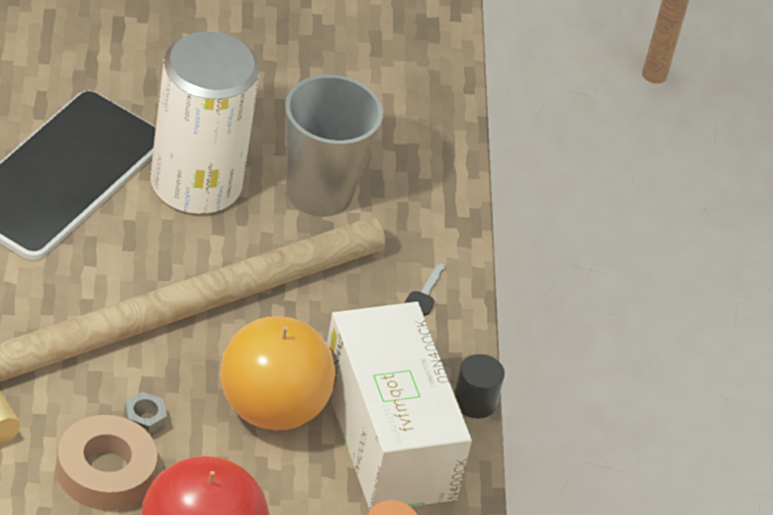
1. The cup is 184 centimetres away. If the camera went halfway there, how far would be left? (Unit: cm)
92 centimetres.
